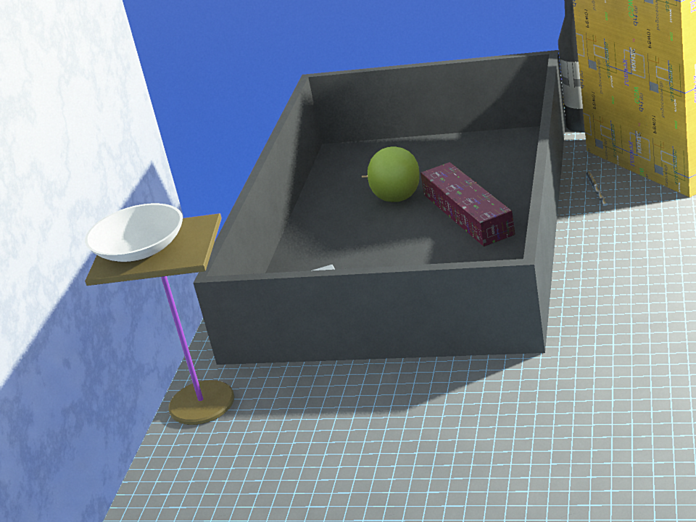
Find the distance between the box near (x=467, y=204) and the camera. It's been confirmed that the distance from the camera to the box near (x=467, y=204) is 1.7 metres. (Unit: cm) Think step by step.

Distance from the camera ~ 170.0 cm (given)
So the depth is 170.0 cm.
